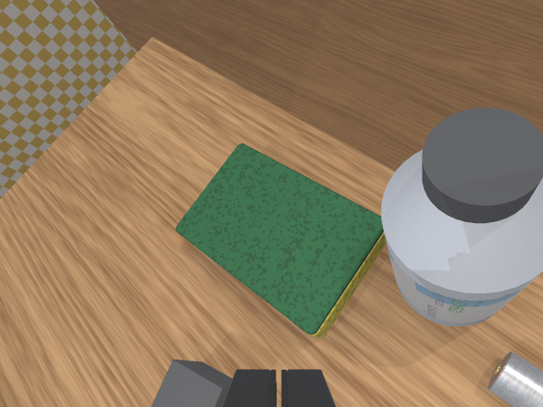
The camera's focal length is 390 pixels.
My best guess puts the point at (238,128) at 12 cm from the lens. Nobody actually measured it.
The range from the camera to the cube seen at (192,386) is 20 cm.
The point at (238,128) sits 31 cm from the camera.
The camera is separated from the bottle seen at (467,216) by 11 cm.
